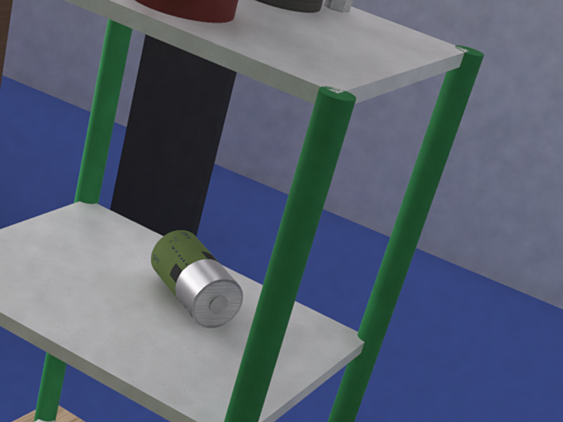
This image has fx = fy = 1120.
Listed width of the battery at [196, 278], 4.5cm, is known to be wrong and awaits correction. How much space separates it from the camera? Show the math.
Real span ≈ 3.2 cm
Endpoints: (175, 295), (218, 261)
Span in the image = sqrt((218 - 175)^2 + (295 - 261)^2) = 55 px
Distance = focal length * real span / span in the image = 1120 * 3.2 / 55 = 65.2 cm
